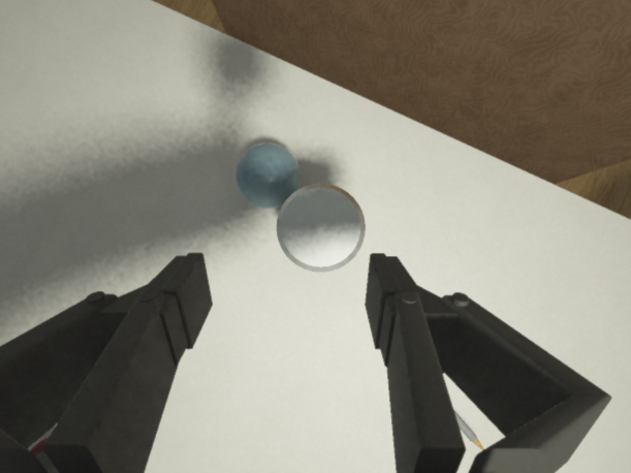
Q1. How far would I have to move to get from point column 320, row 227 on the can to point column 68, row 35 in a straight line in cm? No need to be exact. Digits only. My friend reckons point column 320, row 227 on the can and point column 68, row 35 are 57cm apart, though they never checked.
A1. 42

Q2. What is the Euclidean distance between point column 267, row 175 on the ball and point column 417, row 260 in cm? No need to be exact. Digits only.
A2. 19

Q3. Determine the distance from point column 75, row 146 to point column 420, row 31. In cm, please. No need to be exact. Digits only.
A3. 68

